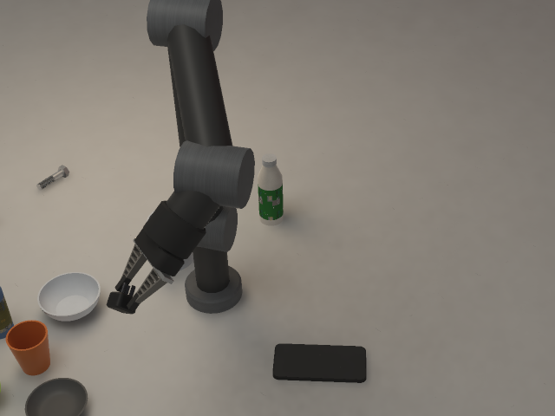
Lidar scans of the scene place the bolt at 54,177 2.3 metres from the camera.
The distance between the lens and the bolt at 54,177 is 2.3 metres.
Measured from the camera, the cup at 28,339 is 1.79 metres away.
